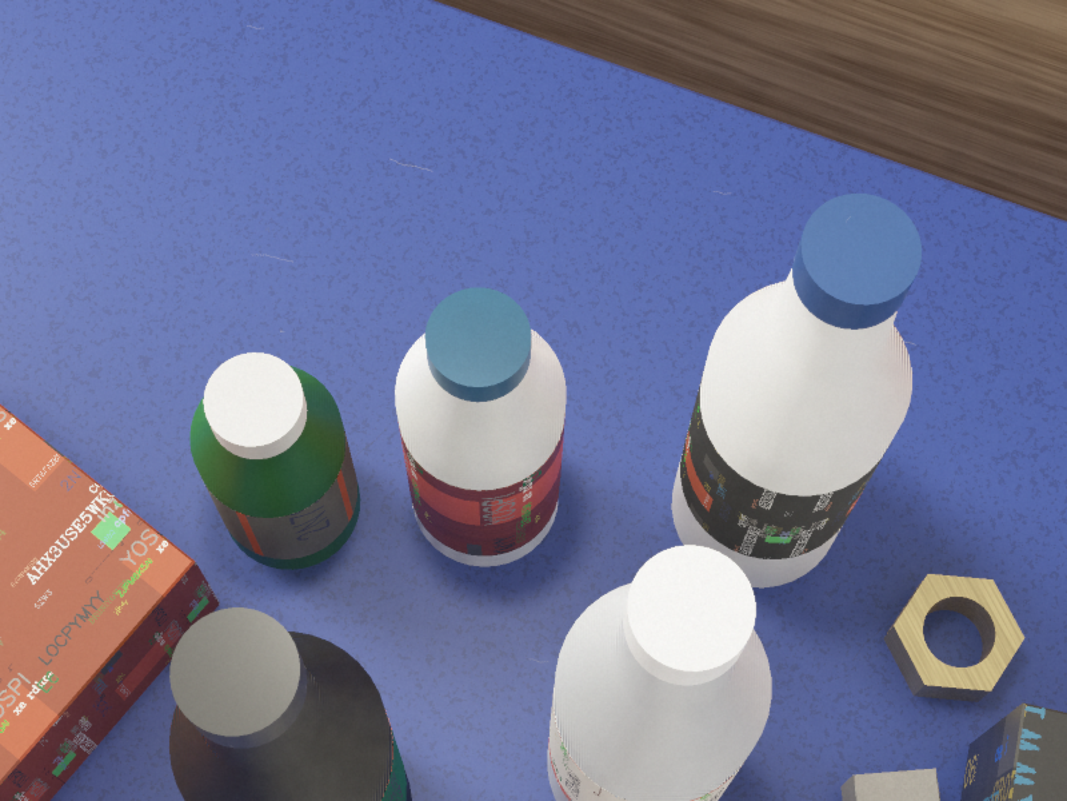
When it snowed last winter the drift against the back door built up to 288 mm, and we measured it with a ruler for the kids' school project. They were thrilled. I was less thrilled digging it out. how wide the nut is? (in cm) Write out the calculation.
Distance from the camera ~ 68.6 cm
Endpoints: (906, 606), (1002, 670)
Span in the image = sqrt((1002 - 906)**2 + (670 - 606)**2) = 115 px
Focal length ~ 2030 px
Physical span = distance from the camera * span in the image / focal length = 68.6 * 115 / 2030 = 3.9 cm
